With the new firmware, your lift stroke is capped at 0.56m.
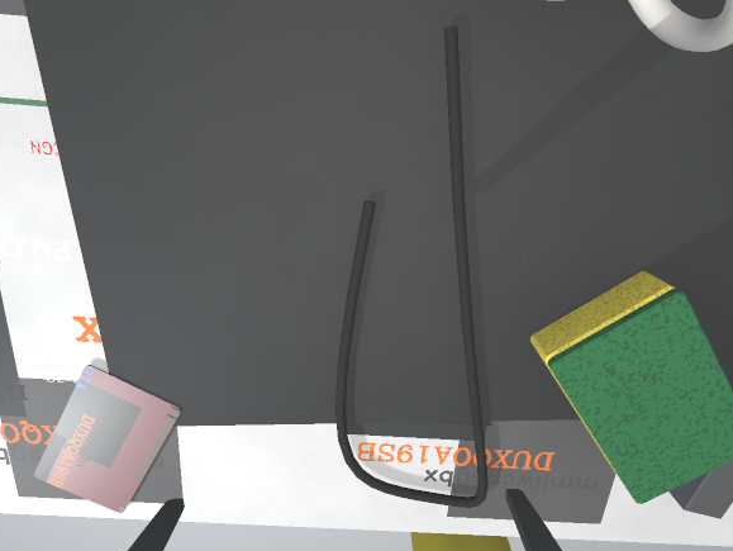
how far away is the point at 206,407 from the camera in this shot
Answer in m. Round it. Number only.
0.25
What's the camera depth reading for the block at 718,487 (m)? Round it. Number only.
0.25
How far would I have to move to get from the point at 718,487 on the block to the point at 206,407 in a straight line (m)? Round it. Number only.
0.29
